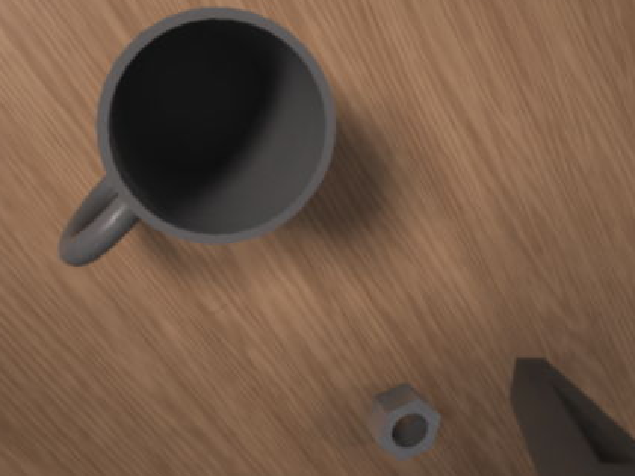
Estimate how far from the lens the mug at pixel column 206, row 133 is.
269 millimetres
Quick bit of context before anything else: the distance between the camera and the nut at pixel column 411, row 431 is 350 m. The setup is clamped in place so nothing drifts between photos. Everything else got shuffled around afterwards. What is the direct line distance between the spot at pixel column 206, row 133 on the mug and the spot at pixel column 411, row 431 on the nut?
197 millimetres
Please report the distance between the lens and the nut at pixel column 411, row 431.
350 m can't be right. It looks like about 347 millimetres.
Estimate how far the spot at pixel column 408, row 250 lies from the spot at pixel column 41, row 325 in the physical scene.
179 millimetres
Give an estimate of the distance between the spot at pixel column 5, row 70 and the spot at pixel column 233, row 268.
130 millimetres
